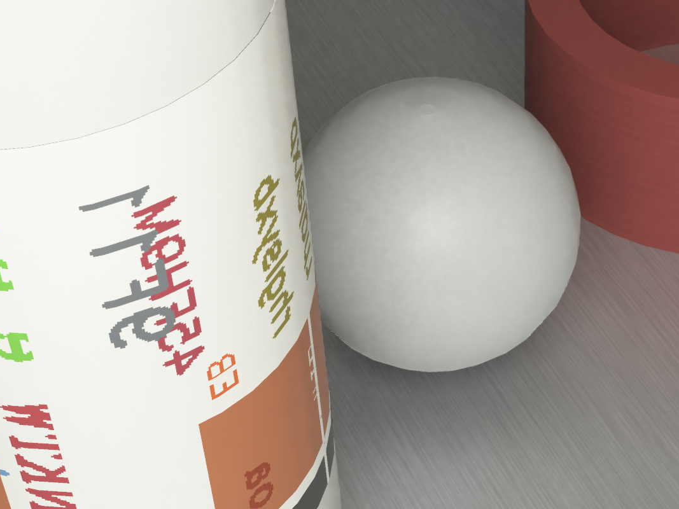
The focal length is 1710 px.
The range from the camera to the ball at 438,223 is 35 centimetres.
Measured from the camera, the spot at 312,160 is 37 centimetres away.
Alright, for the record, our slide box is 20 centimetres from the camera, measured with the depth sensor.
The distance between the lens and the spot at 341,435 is 39 centimetres.
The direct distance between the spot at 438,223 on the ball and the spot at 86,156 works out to 13 centimetres.
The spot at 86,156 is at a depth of 24 centimetres.
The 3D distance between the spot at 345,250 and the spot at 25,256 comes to 12 centimetres.
